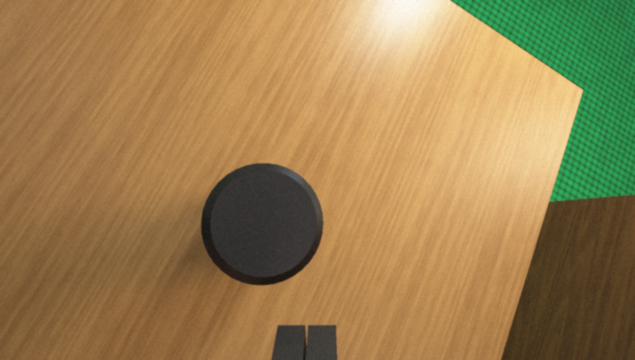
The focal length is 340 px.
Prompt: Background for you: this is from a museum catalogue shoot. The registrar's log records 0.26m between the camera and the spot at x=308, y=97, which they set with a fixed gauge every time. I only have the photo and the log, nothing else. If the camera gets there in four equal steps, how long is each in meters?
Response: 0.065

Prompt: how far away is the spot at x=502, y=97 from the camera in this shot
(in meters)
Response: 0.304

